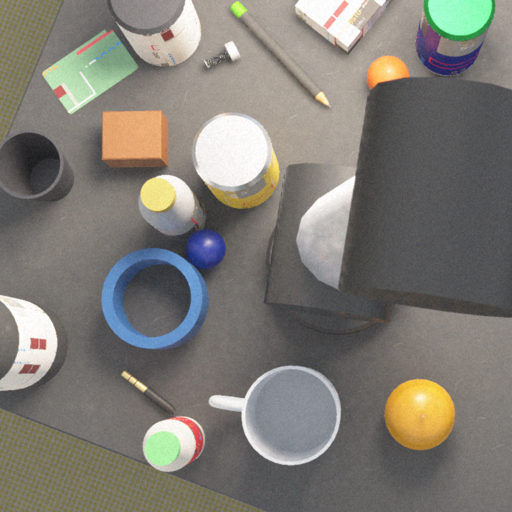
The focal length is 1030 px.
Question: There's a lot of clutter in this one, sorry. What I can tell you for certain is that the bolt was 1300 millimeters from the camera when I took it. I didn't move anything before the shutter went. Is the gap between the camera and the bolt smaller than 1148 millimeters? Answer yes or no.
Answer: No

